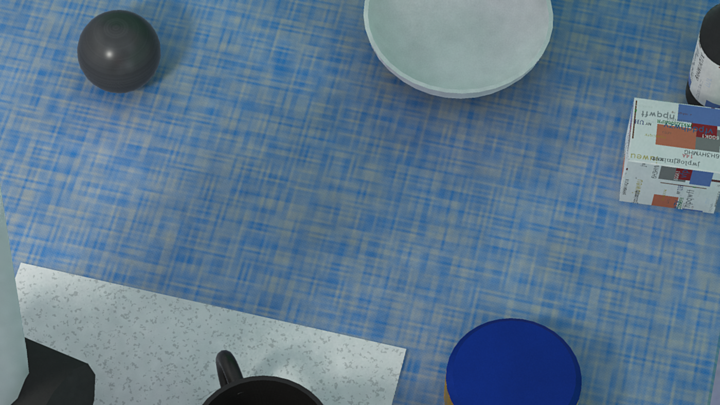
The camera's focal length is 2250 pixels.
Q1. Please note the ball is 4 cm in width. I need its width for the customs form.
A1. 4 cm.

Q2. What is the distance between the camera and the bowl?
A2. 112 cm.

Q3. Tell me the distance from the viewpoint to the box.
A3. 105 cm.

